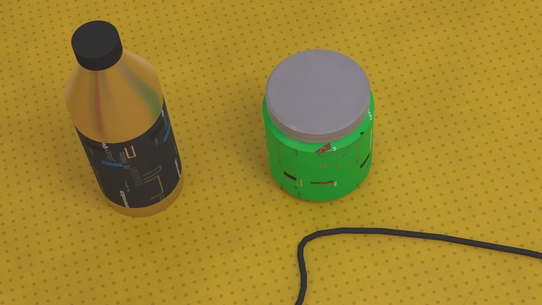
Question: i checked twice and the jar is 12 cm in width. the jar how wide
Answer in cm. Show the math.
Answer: Real span = 12.0 cm, as given
No estimate is needed, so the answer is 12.0 cm.
